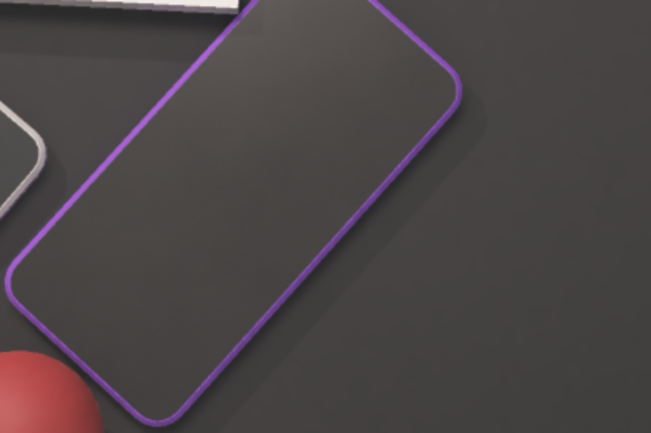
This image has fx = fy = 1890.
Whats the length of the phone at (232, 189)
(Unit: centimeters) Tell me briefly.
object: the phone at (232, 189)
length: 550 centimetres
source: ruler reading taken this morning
About 15.8 centimetres, going by the photo. Is 550 centimetres a typo?
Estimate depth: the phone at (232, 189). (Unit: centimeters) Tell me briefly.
That's 63.6 centimetres.
